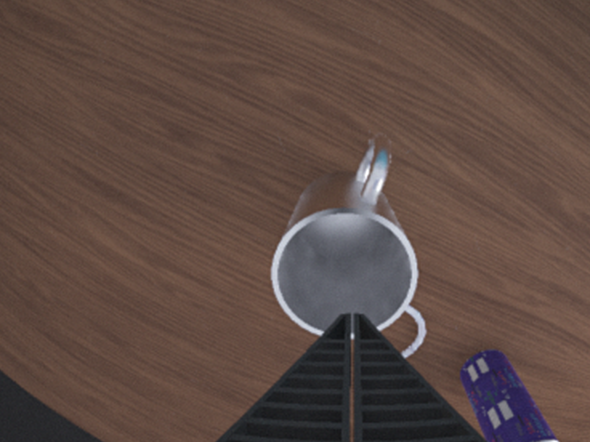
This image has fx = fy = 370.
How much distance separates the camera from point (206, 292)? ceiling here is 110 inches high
13 inches
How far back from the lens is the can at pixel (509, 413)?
9.1 inches
